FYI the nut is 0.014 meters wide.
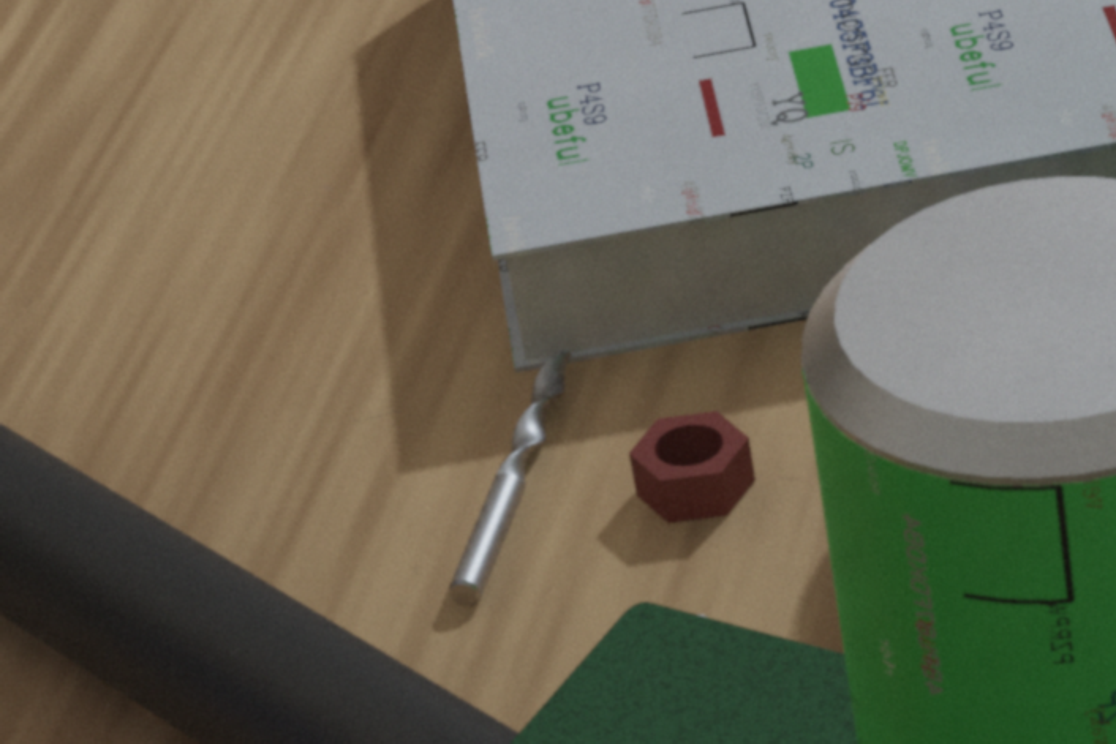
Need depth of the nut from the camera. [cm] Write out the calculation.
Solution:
Real size: about 1.4 cm (from the question)
Endpoints: (633, 475), (751, 459)
Size in the image = sqrt((751 - 633)^2 + (475 - 459)^2) = 119 px
Focal length: about 4240 px
Distance = focal length * real size / size in the image = 4240 * 1.4 / 119 = 49.9 cm
